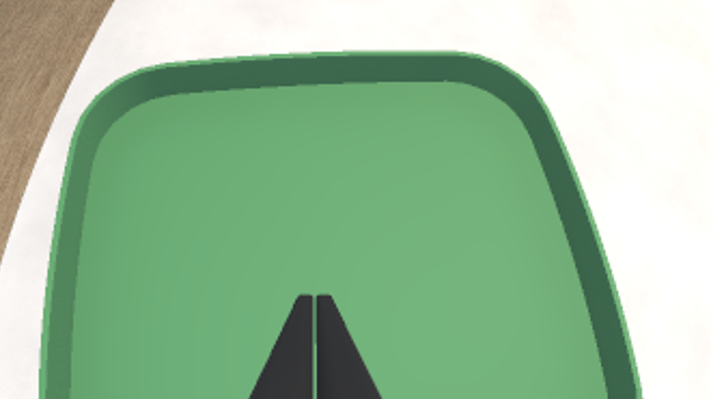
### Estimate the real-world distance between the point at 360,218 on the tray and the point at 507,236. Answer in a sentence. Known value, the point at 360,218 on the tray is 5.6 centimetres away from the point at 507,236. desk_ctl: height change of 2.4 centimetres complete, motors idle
The vector from the point at 360,218 on the tray to the point at 507,236 has a length of 5.6 centimetres.

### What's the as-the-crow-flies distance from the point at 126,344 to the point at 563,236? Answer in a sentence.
Measured in 3D, the distance from the point at 126,344 to the point at 563,236 is 16.4 centimetres.

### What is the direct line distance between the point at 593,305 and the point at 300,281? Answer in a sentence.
A string stretched from the point at 593,305 to the point at 300,281 would measure 10.8 centimetres.

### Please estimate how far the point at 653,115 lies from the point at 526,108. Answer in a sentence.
As the crow flies, the point at 653,115 to the point at 526,108 is 9.7 centimetres.

